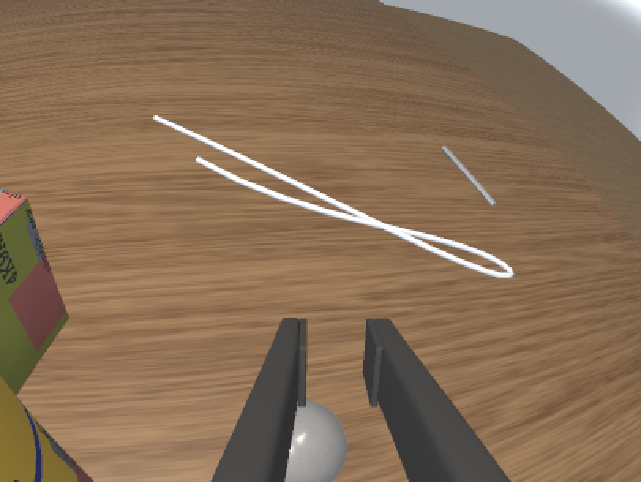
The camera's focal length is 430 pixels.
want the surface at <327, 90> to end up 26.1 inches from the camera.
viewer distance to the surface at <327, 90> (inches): 17.4
